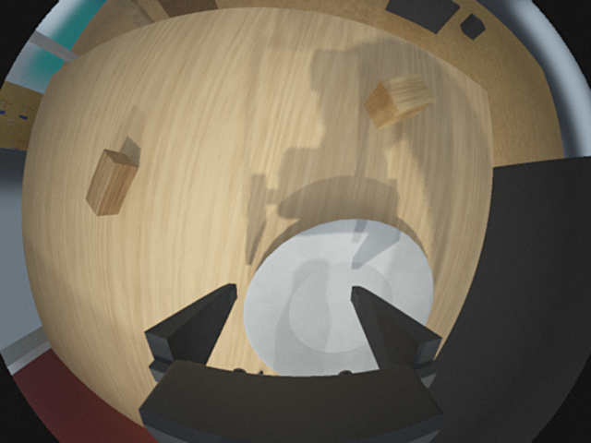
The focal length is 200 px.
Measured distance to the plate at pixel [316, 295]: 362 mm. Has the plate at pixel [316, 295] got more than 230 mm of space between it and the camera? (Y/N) Y
